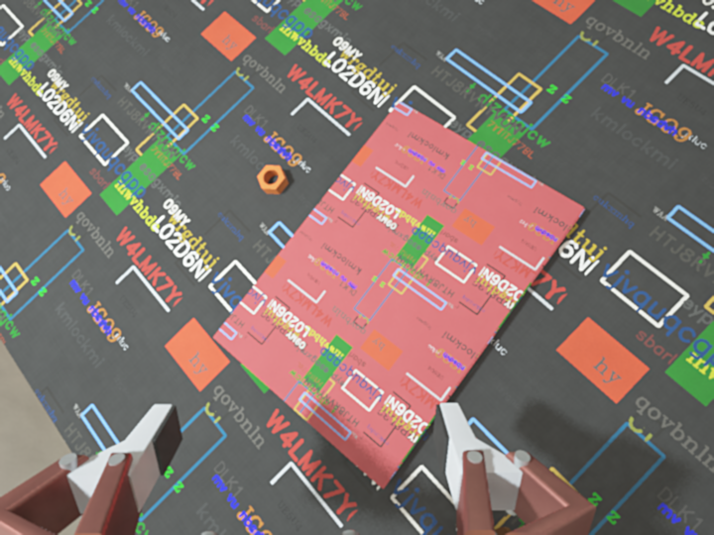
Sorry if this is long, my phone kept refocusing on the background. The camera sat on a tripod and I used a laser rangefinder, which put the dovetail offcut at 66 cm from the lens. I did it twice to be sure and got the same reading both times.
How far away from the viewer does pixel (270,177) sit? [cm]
about 26.8 cm
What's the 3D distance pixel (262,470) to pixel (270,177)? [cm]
about 17.9 cm
